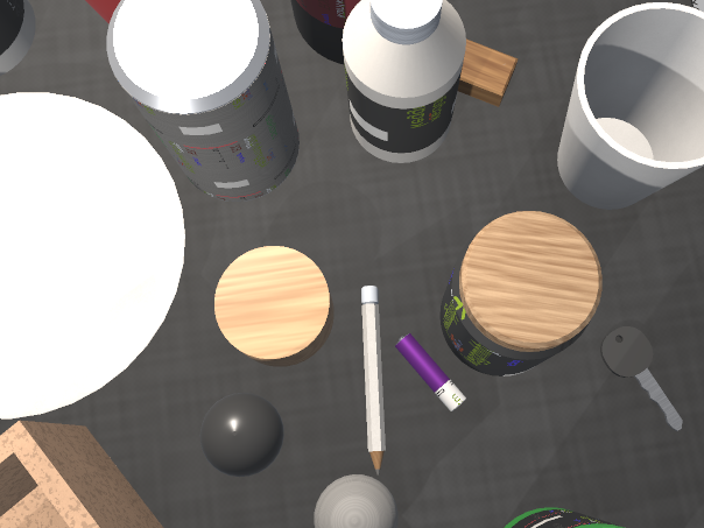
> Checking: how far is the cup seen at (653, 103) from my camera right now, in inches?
16 in
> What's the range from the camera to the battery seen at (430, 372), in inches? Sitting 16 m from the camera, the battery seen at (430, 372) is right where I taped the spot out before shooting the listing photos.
16 m can't be right. It looks like about 15.7 in.
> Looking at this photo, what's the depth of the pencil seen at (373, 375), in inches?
15.8 in
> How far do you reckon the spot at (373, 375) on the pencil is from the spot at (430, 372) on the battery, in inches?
1.1 in
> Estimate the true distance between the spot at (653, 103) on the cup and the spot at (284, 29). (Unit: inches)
8.1 in
